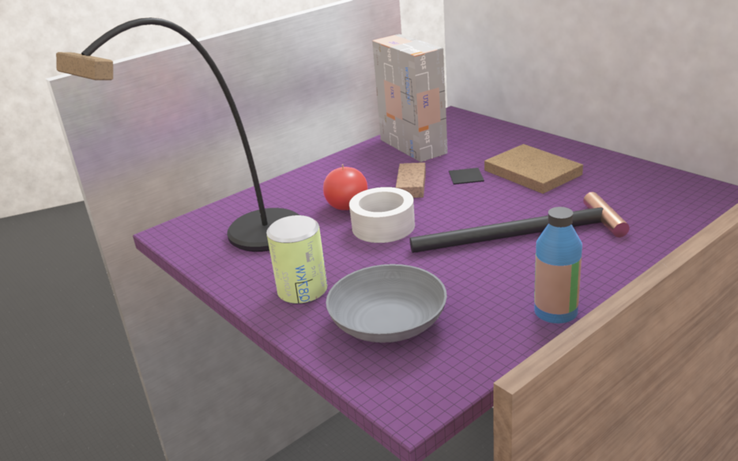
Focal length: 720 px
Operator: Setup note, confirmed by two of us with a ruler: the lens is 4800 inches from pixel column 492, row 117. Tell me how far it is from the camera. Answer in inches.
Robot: I think there's been a mix-up: it looks like 63.4 inches, not 4800 inches.
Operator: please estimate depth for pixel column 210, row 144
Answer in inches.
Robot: 59.9 inches
